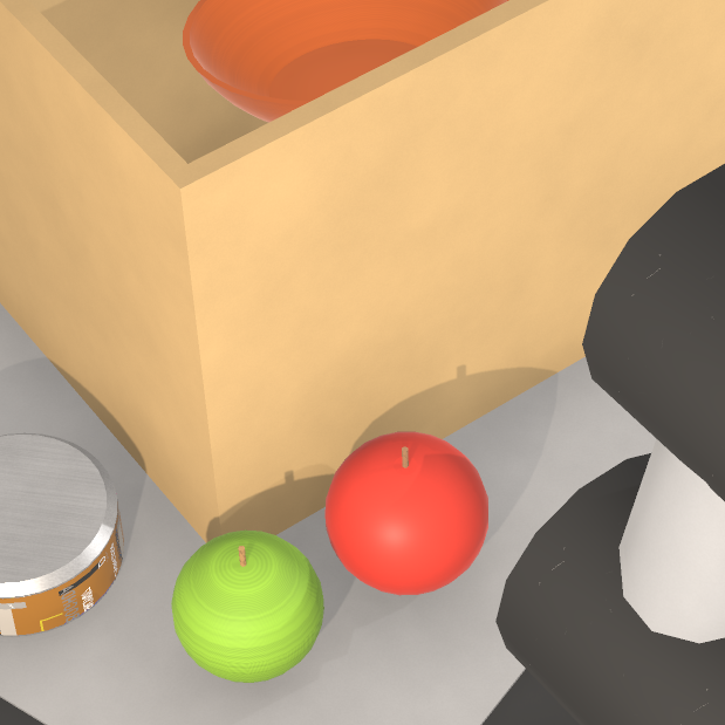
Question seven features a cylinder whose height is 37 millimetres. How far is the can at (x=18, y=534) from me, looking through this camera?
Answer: Looks like 1065 millimetres.
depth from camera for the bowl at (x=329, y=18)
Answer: Roughly 1149 millimetres.
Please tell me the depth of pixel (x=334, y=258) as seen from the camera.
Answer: Estimated at 1010 millimetres.
